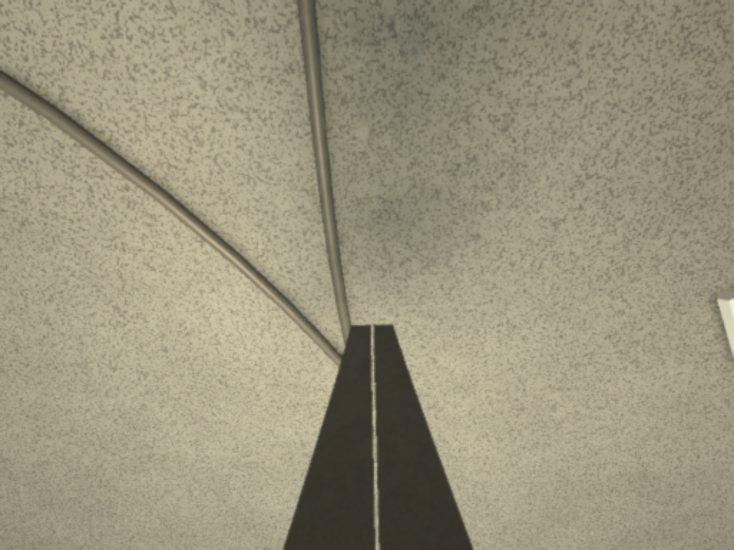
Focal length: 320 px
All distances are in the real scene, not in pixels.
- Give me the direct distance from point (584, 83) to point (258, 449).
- 10.9 in
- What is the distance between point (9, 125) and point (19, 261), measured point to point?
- Close to 2.6 in.
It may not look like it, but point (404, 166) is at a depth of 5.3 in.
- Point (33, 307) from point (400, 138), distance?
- Straight line: 8.2 in.
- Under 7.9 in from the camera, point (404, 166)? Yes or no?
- Yes
